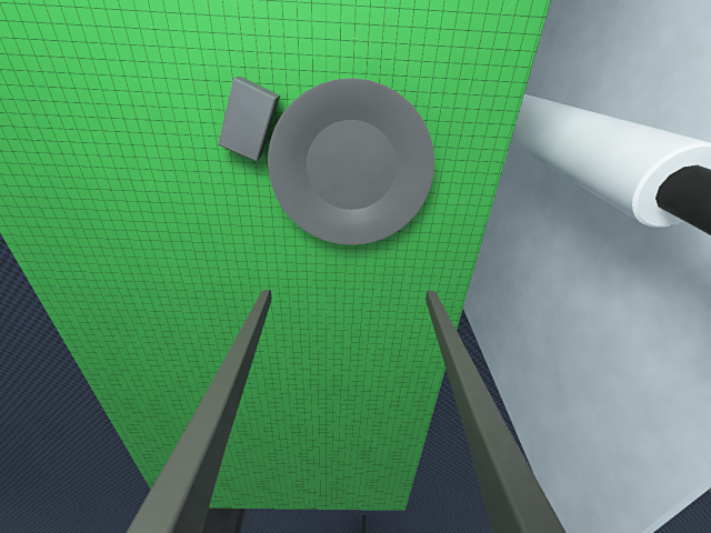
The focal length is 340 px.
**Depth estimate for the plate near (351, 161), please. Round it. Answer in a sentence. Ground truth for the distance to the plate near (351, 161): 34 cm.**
The stated value is 34 cm.

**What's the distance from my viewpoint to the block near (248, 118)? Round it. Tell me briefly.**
30 cm.

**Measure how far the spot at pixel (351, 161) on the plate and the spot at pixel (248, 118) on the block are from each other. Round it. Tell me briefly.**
Straight line: 10 cm.

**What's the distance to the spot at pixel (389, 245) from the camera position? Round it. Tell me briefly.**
40 cm.

